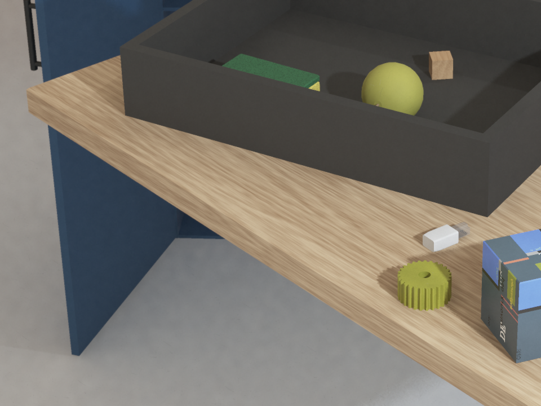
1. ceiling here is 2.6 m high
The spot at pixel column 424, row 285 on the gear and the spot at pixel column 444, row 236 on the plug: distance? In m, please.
0.09
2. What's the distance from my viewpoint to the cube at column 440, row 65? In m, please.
1.9
